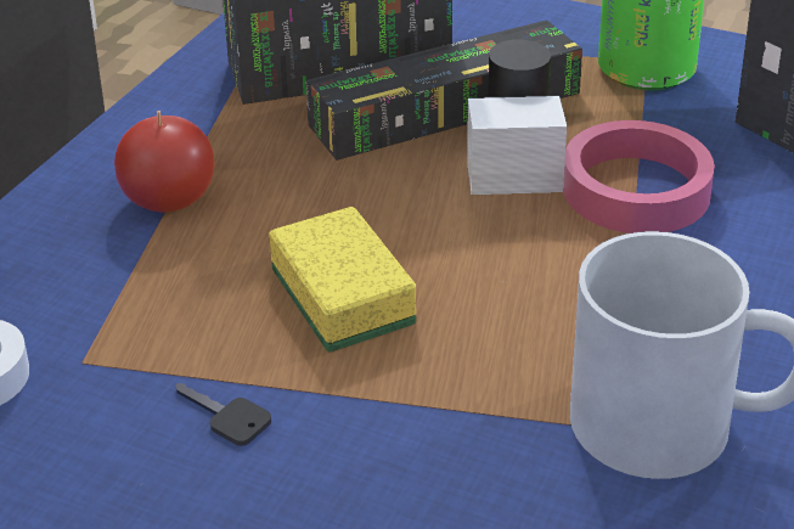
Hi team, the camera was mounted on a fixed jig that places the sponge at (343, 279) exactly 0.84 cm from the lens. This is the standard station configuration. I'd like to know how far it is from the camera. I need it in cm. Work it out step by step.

0.84 cm can't be right, so I'll go by the picture.
Actual size ≈ 6.2 cm
Endpoints: (297, 307), (385, 248)
Apparent size = √((385 − 297)² + (307 − 248)²) = 106 px
Focal length ≈ 1430 px
Distance from the camera = focal length × actual size / apparent size = 1430 × 6.2 / 106 = 83.6 cm
